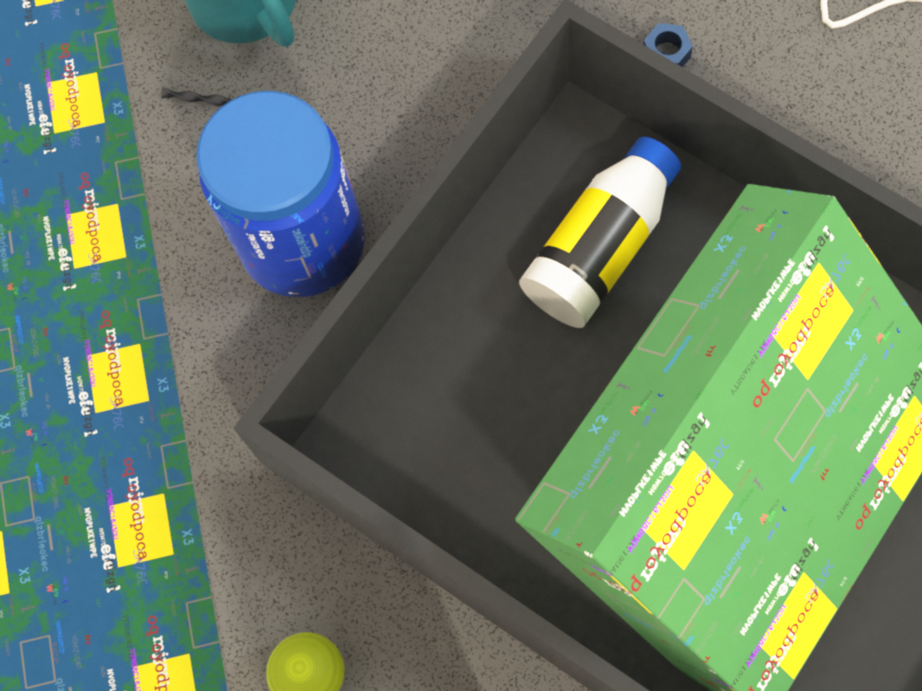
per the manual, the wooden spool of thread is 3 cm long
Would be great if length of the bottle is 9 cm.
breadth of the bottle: 4 cm
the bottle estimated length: 12 cm
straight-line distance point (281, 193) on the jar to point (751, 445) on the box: 26 cm
